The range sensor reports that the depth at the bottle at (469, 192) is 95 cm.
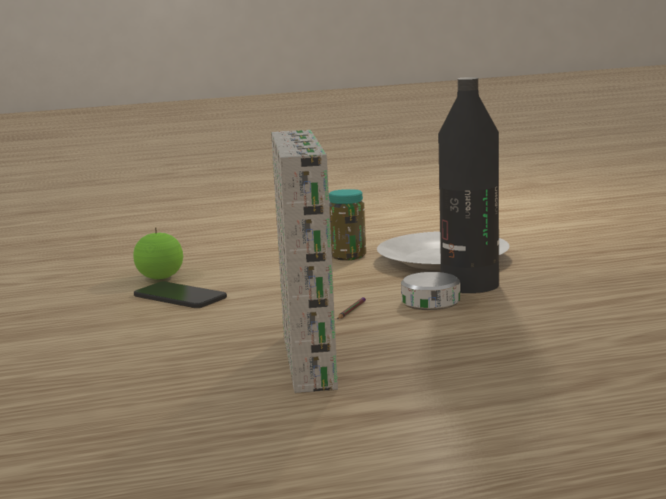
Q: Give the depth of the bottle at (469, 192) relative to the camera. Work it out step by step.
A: Depth ≈ 95.0 cm (given)
There's nothing to calculate: the depth is 95.0 cm.
